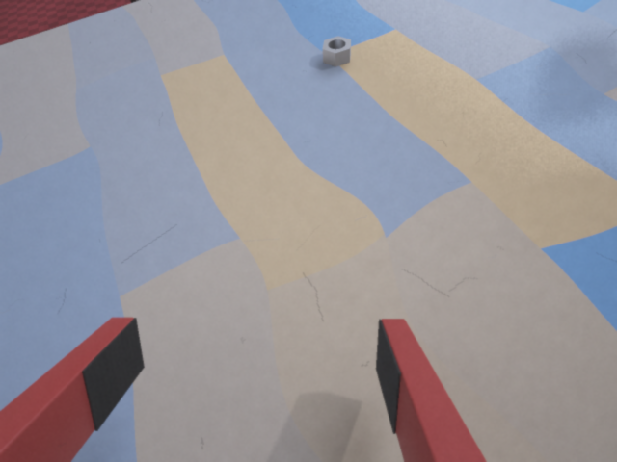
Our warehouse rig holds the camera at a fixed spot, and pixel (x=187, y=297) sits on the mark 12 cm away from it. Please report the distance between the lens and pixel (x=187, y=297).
12 cm
